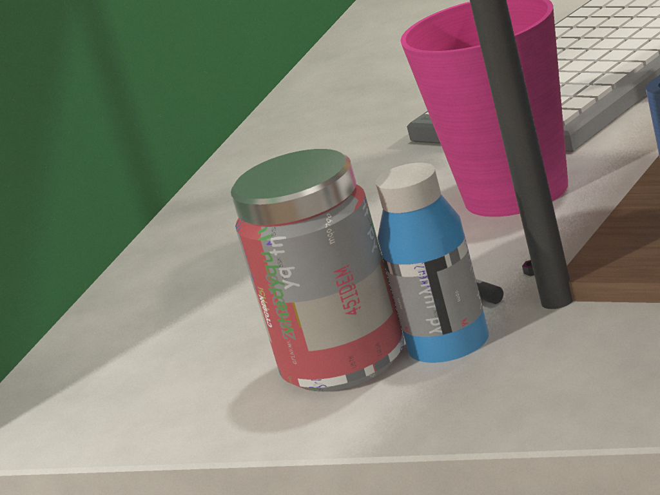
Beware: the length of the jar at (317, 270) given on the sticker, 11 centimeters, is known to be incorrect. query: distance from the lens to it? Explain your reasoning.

True size ≈ 12.1 cm
Edge pixels: (284, 155), (350, 386)
Size in the image = sqrt((350 - 284)^2 + (386 - 155)^2) = 240 px
Focal length ≈ 1860 px
Depth = focal length * true size / size in the image = 1860 * 12.1 / 240 = 93.8 cm
